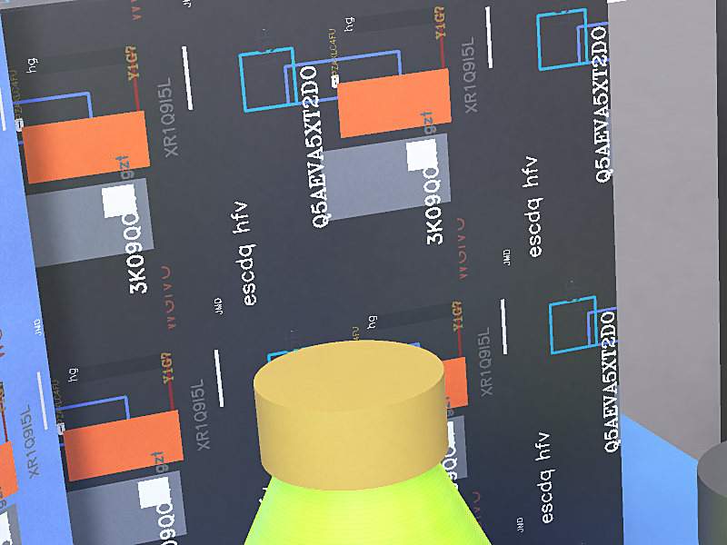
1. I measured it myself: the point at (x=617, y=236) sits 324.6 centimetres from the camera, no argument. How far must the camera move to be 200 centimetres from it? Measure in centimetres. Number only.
124.6
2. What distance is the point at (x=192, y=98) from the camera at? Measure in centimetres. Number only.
45.2
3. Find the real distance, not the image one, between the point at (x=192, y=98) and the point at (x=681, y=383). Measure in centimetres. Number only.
218
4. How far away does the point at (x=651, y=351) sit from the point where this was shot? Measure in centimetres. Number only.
269.1
